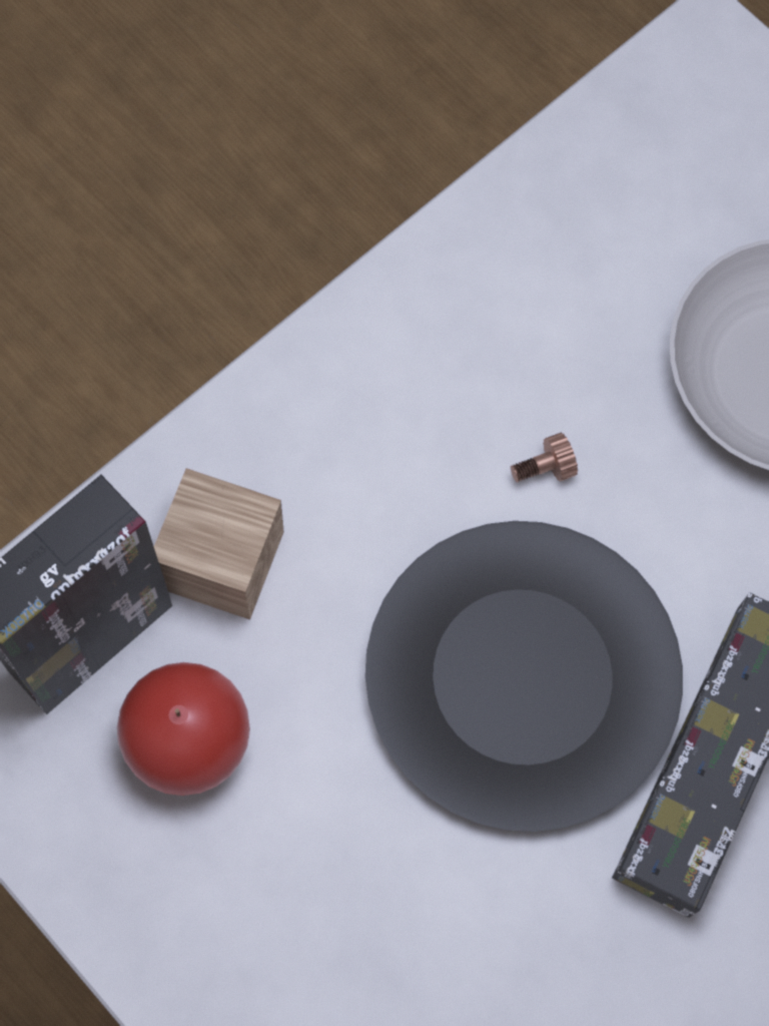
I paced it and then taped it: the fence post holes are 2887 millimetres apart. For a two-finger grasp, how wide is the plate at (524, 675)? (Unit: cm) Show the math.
Distance from the camera ≈ 108.6 cm
Endpoints: (365, 676), (682, 676)
Apparent size = 682 − 365 = 317 px
Focal length ≈ 1810 px
Physical size = distance from the camera × apparent size ÷ focal length = 108.6 × 317 ÷ 1810 = 19.0 cm
